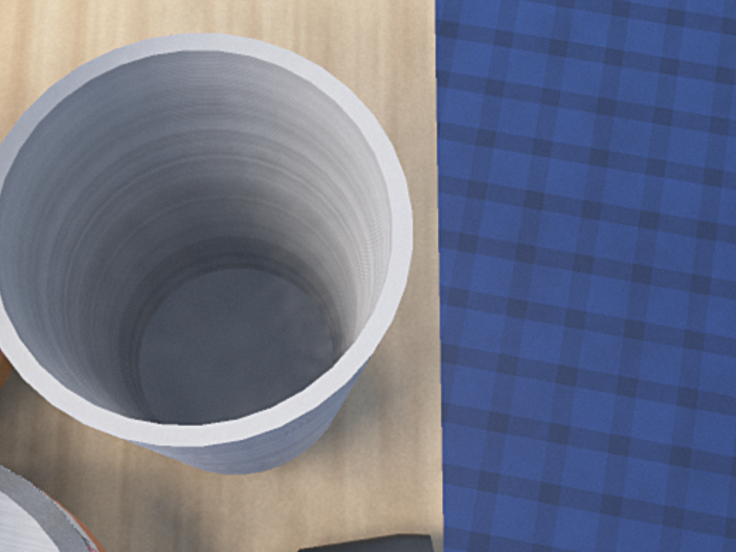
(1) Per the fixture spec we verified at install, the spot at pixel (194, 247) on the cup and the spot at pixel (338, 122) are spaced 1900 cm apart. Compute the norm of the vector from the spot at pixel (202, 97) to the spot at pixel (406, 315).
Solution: About 7.8 cm.
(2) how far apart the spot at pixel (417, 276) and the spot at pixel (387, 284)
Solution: About 8.6 cm.
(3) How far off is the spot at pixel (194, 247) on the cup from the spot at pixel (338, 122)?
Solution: I think there's been a mix-up: it looks like 6.6 cm, not 1900 cm.
